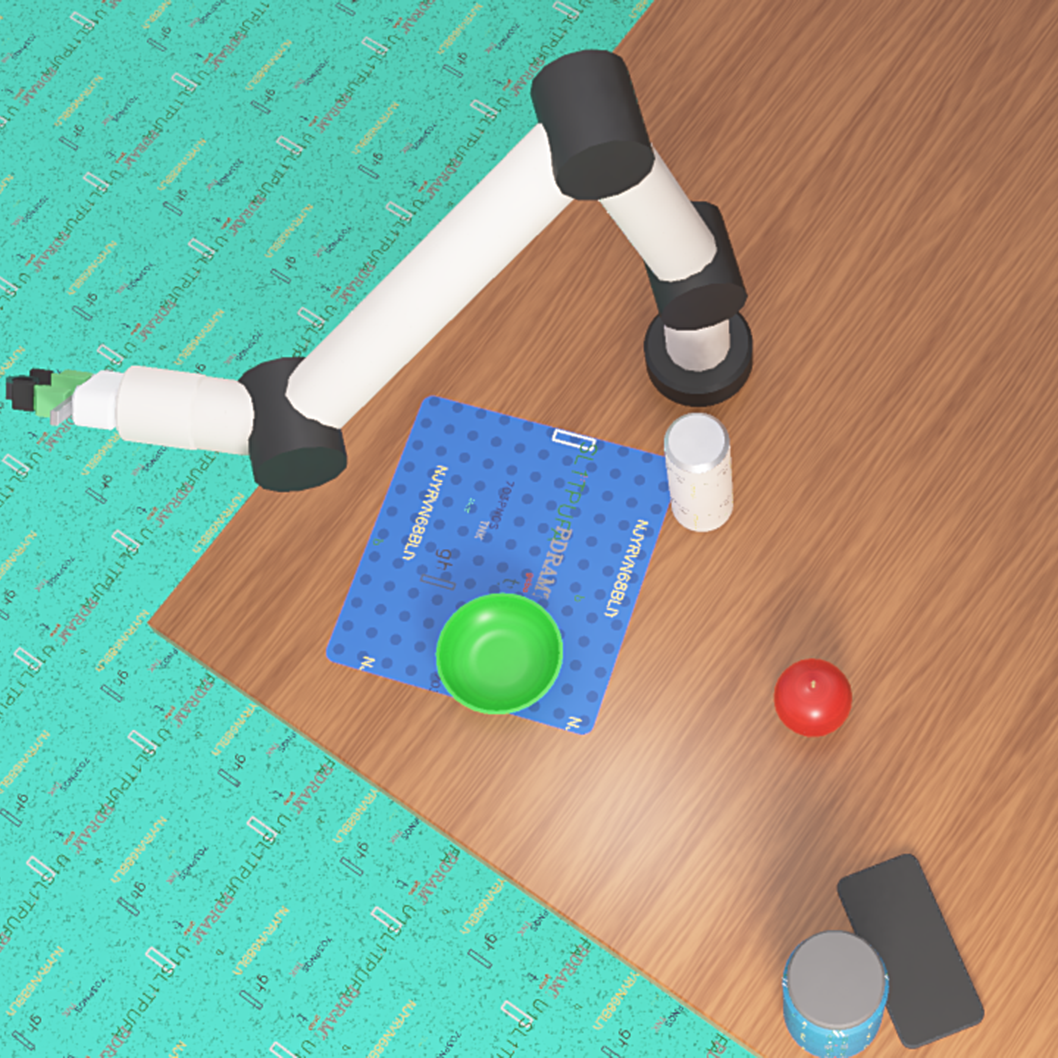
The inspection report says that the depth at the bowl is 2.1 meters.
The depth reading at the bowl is 2.1 meters.
